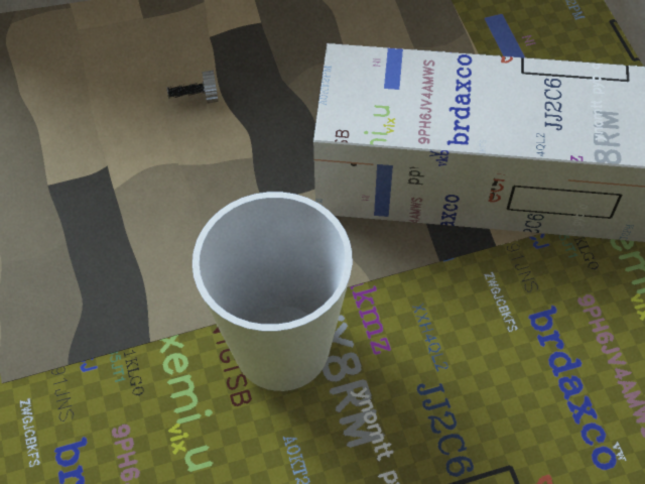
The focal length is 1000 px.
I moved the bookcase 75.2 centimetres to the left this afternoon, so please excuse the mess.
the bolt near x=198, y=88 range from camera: 60.4 centimetres
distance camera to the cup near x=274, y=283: 52 centimetres
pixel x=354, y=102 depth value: 52.3 centimetres
